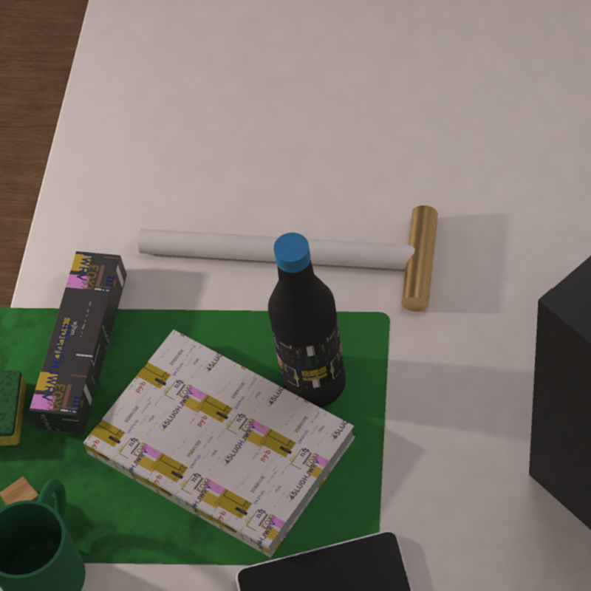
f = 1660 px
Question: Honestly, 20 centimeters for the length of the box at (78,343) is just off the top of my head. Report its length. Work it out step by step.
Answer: Distance from the camera ≈ 159.2 cm
Endpoints: (54, 430), (102, 254)
Apparent span = √((102 - 54)² + (430 - 254)²) = 182 px
Real span = distance from the camera × apparent span / focal length = 159.2 × 182 / 1660 = 17.5 cm
